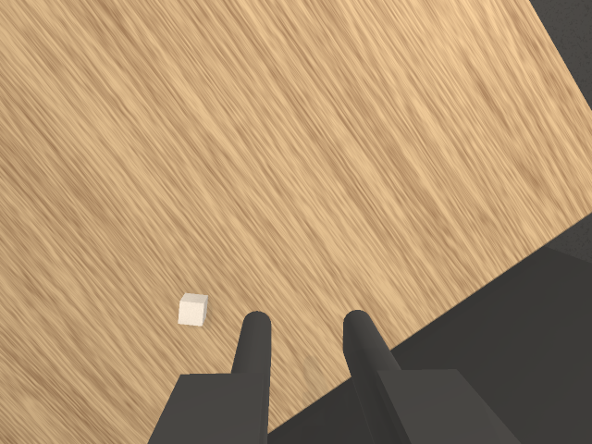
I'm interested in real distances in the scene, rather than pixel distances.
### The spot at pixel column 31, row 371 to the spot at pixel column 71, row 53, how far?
The distance is about 24.1 centimetres.

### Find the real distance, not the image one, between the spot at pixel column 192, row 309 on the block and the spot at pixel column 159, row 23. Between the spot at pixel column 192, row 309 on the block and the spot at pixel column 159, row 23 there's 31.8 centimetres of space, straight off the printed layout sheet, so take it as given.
It comes to 31.8 centimetres.

